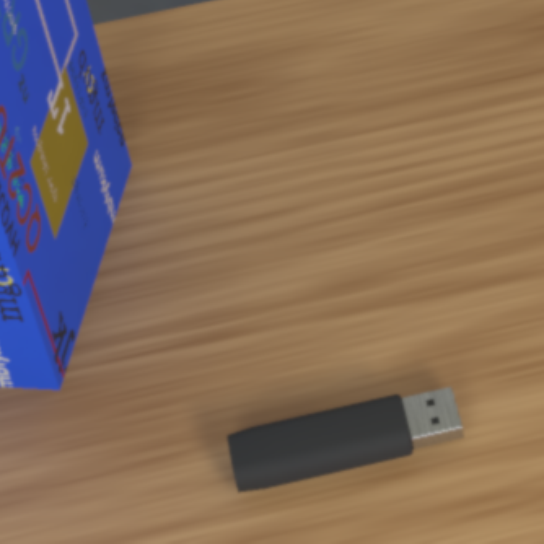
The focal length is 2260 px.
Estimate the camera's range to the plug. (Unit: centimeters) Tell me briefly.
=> 50.9 centimeters, roughly.
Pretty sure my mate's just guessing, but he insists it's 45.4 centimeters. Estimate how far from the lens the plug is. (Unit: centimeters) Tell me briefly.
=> About 50.9 centimeters.
